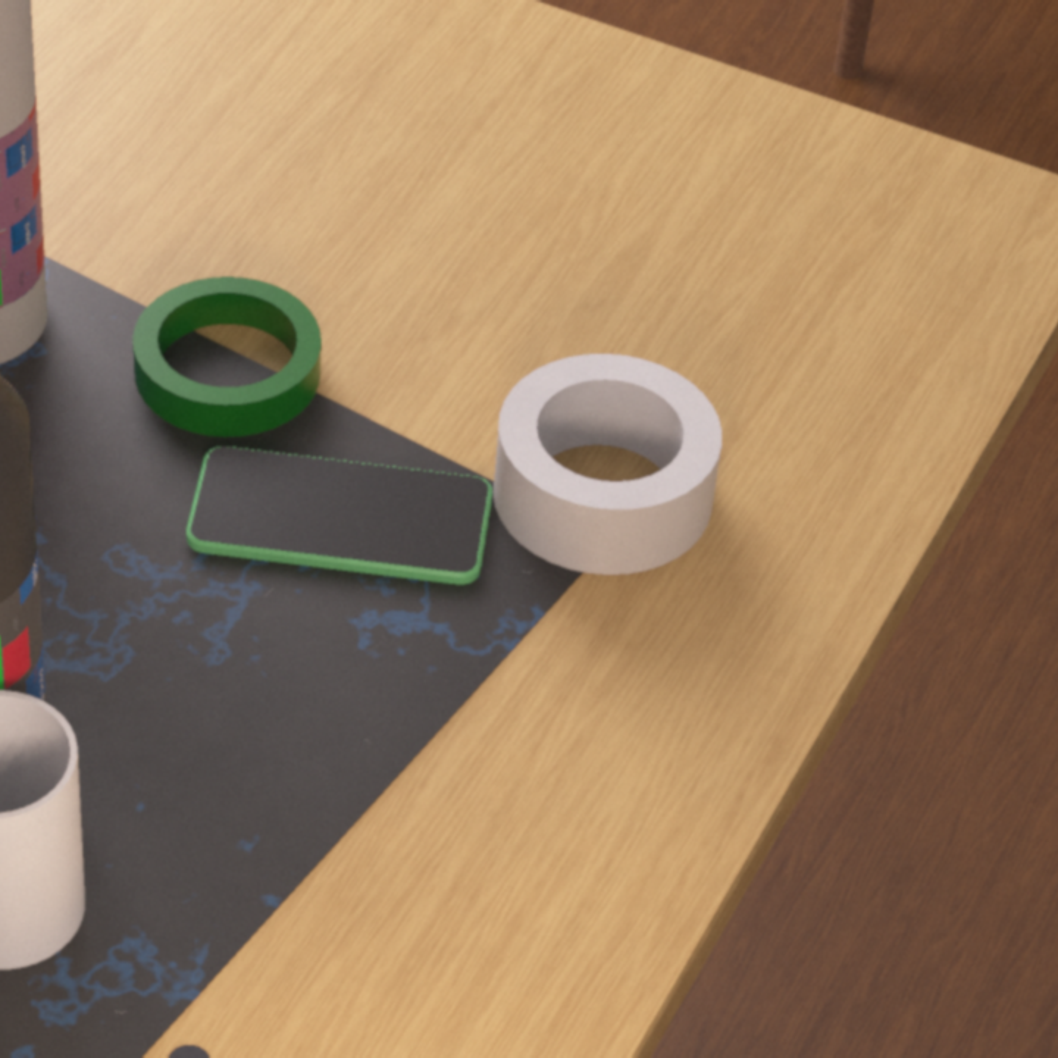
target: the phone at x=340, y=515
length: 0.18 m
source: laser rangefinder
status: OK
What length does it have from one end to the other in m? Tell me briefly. It's 0.18 m long.
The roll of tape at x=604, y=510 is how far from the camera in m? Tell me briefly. 1.96 m.
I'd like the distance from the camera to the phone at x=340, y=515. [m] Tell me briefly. It's 2.02 m away.
